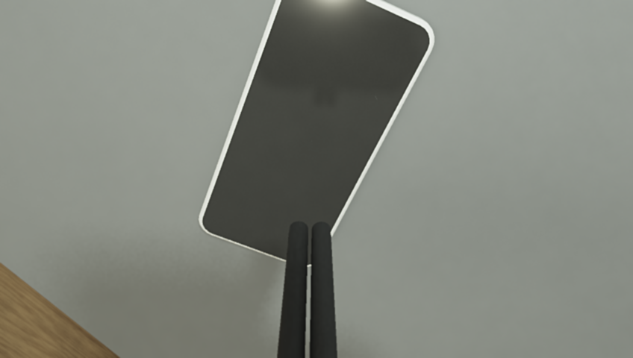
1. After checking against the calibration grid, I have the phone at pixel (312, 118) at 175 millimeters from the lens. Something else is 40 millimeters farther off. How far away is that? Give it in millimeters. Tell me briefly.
That would be 215 millimeters.
